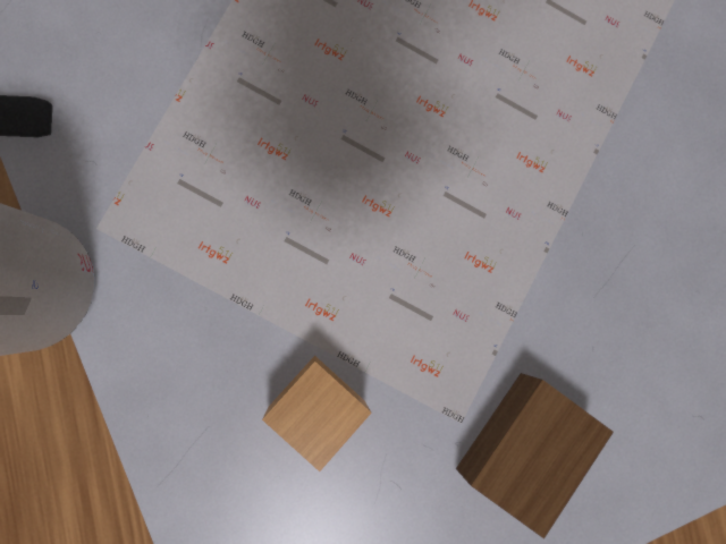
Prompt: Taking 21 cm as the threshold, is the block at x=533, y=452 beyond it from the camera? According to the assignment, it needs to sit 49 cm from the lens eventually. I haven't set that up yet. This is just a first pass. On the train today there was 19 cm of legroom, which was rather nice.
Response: yes

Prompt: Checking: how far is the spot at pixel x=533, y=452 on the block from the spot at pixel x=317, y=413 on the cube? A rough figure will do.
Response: around 10 cm

